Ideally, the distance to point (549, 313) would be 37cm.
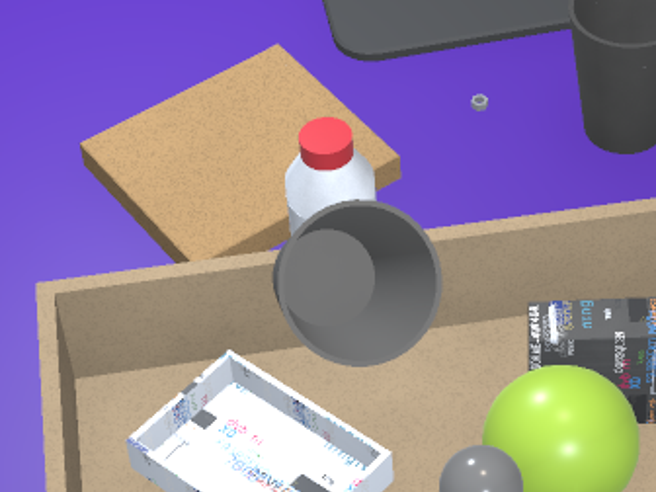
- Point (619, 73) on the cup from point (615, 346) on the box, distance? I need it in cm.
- Around 21.1 cm.
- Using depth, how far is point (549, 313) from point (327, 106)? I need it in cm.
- Around 26.9 cm.
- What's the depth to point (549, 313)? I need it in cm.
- Around 116.6 cm.
